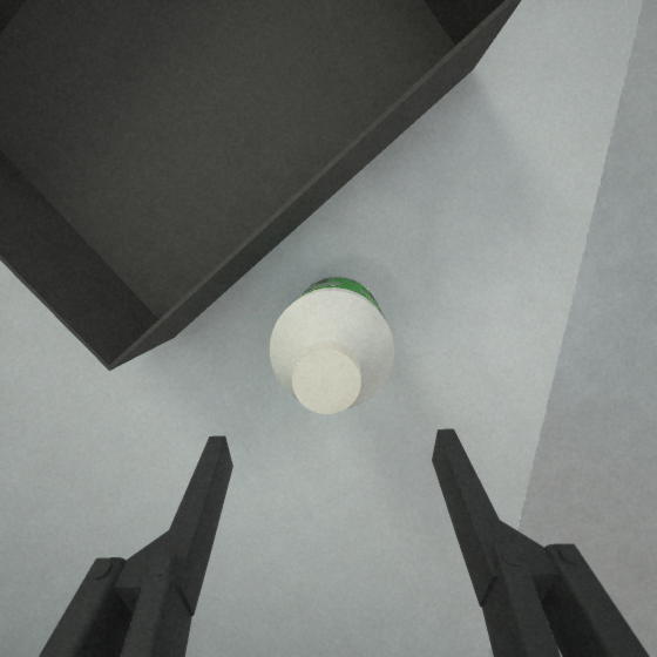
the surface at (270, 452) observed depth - 32 centimeters.
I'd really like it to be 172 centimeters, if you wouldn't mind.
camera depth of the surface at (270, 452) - 32 centimeters.
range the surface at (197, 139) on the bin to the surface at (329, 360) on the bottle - 22 centimeters.
